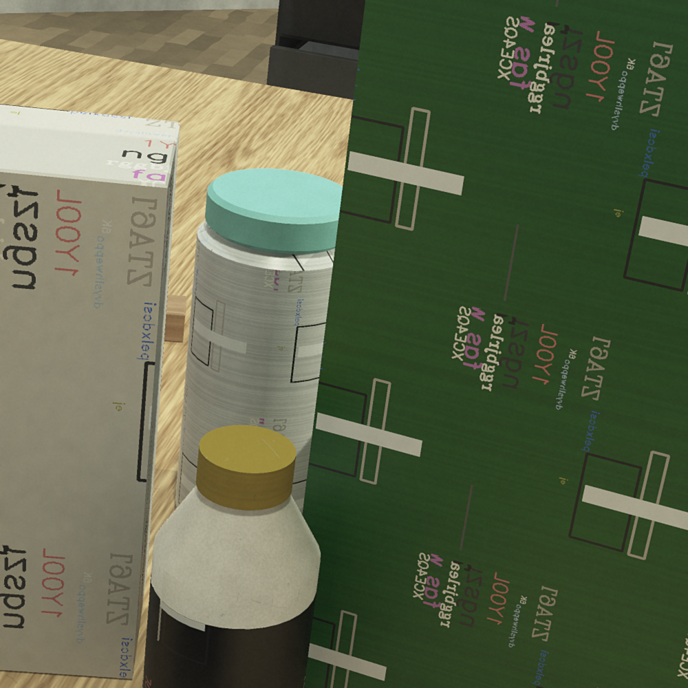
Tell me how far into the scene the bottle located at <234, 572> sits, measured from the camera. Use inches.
approx. 18 in
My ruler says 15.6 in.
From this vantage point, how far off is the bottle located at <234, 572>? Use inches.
15.6 in
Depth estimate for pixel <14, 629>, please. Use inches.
approx. 18.2 in
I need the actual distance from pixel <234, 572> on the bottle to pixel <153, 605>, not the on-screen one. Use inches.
approx. 1.2 in
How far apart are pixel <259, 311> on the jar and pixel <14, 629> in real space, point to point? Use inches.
approx. 5.1 in
